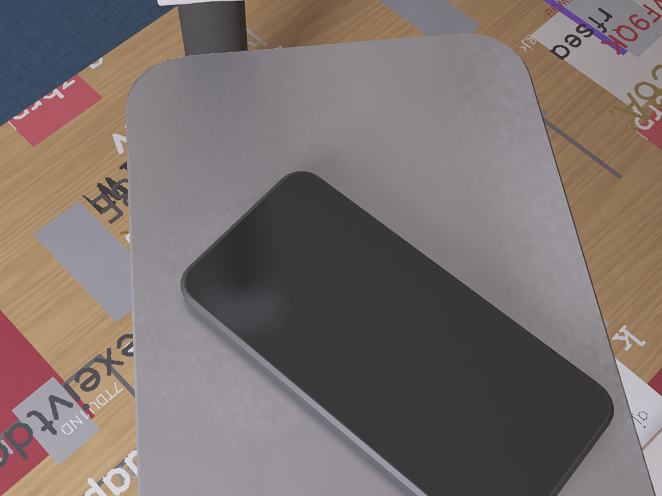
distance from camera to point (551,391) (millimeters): 307
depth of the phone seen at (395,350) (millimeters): 312
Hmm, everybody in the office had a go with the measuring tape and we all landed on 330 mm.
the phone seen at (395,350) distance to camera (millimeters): 330
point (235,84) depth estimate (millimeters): 395
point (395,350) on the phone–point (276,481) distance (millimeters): 62
